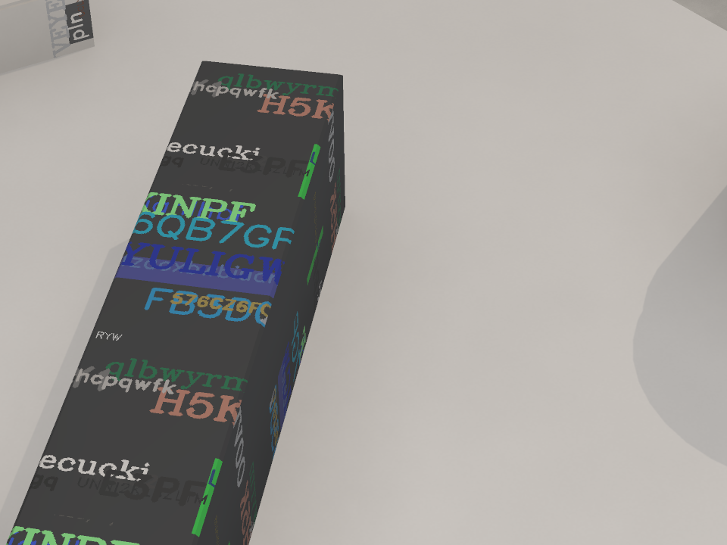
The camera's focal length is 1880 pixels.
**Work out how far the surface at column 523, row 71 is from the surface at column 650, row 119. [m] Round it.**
~0.04 m

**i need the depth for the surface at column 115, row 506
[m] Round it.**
~0.38 m

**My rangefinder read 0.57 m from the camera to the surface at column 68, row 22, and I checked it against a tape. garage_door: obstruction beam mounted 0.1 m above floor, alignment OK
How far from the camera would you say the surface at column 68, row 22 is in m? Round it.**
0.57 m

